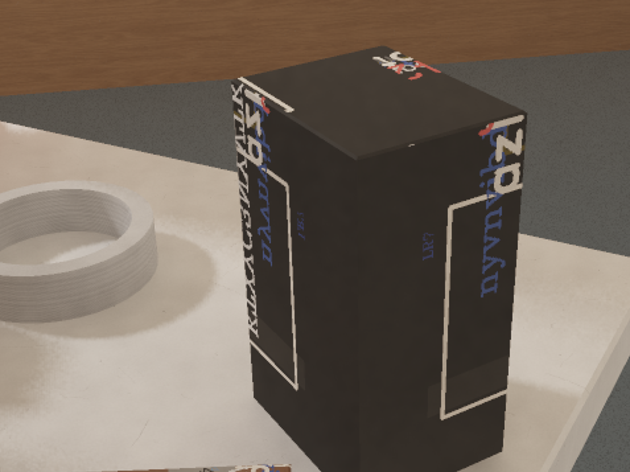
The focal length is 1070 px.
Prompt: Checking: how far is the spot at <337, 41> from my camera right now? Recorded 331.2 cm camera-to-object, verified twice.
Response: 331.2 cm

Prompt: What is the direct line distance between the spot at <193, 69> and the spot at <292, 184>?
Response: approx. 302.4 cm

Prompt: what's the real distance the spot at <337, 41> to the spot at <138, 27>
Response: approx. 61.1 cm

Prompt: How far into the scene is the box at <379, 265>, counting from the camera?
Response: approx. 31.4 cm

